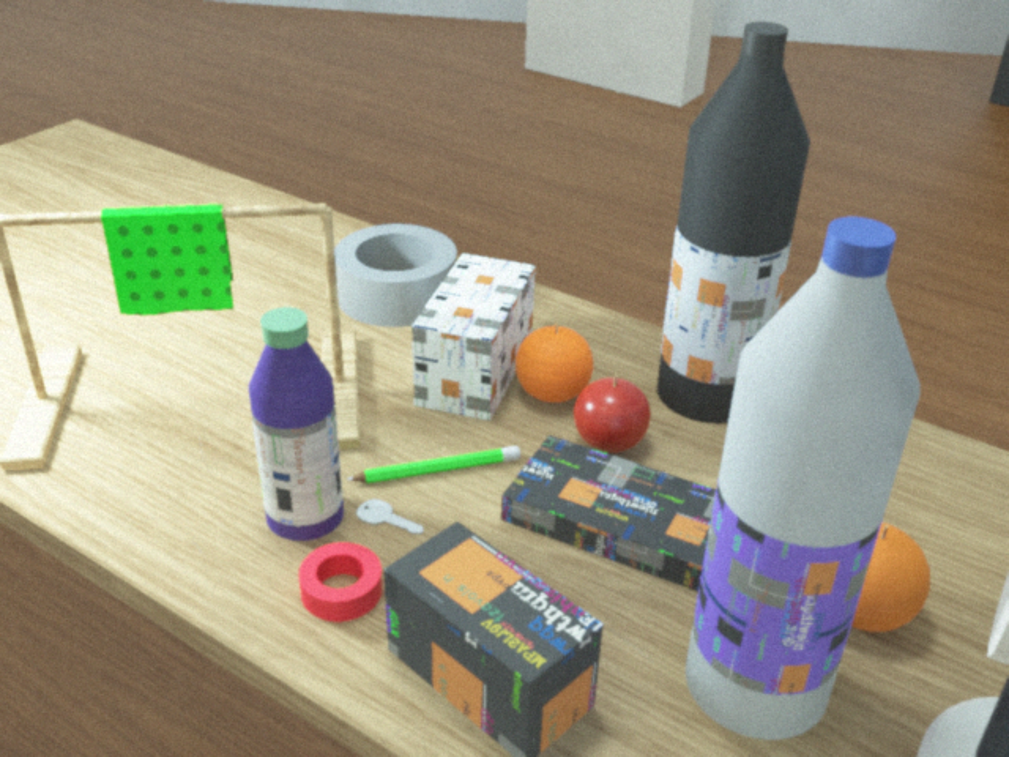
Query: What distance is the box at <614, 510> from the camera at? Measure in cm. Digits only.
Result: 76.3
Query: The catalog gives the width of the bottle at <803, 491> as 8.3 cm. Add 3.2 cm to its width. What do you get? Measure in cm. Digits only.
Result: 11.5
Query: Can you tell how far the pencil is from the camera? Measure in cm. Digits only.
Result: 81.5
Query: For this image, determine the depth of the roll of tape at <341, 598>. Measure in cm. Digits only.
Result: 68.7
